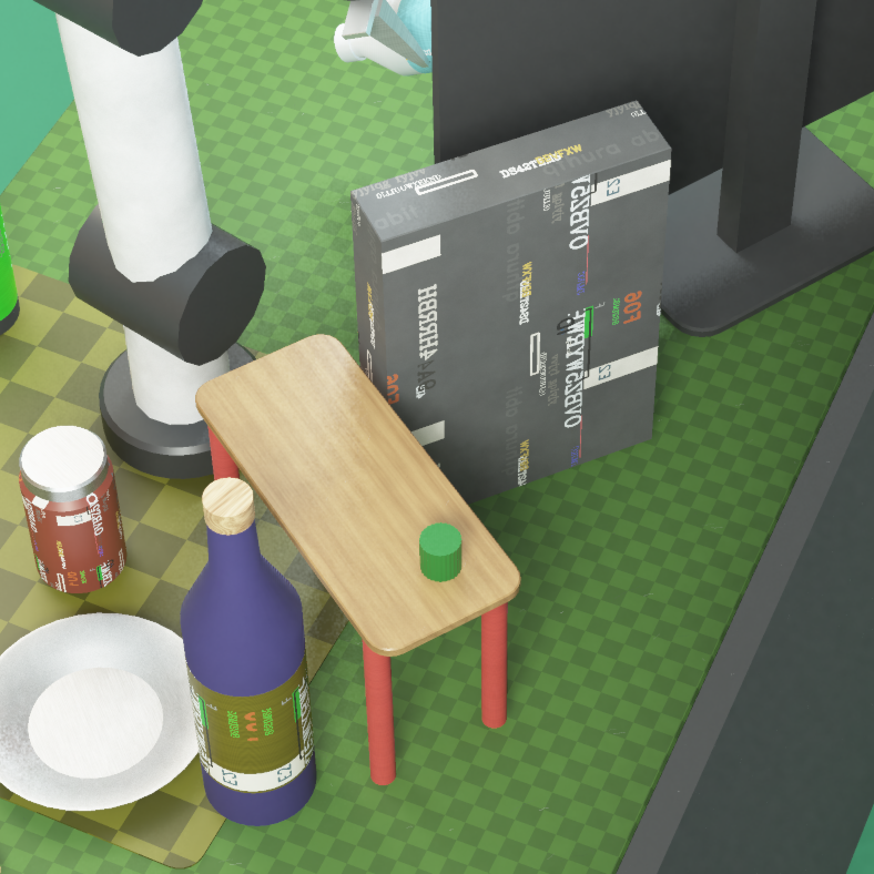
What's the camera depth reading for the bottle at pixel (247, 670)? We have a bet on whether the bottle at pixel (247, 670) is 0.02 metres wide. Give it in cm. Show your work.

True size: about 7.4 cm
Edge pixels: (185, 660), (304, 643)
Size in pixels = sqrt((304 - 185)^2 + (660 - 643)^2) = 120 px
Focal length: about 2770 px
Distance = focal length * true size / size in pixels = 2770 * 7.4 / 120 = 170.8 cm
